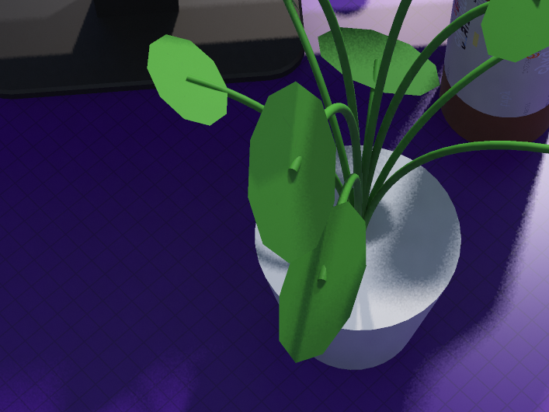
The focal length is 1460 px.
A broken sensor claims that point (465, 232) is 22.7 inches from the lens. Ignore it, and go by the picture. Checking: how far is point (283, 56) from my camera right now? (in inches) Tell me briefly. About 37.8 inches from the camera.
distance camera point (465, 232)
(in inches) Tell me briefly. Maybe 35.8 inches.
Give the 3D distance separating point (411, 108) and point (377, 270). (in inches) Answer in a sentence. It comes to 7.6 inches.
